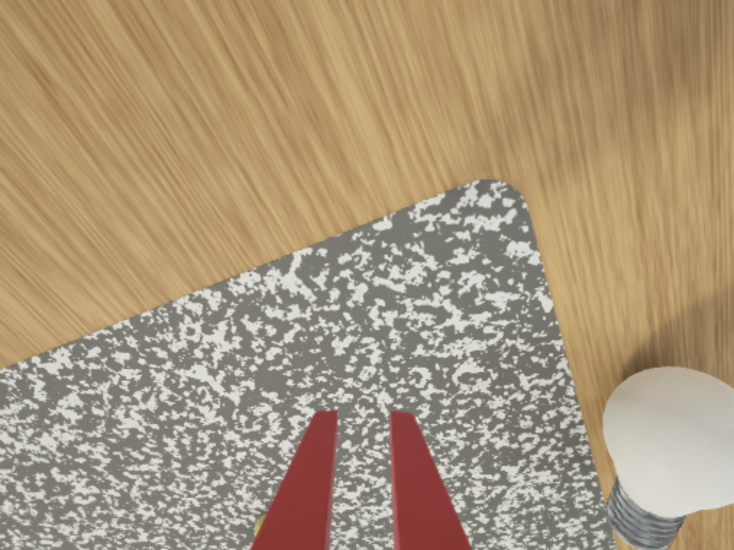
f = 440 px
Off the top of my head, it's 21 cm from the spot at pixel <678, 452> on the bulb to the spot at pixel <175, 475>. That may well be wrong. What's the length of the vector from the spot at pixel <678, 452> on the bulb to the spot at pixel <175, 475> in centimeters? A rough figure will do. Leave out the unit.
20
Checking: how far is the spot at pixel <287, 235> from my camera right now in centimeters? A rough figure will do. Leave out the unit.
14
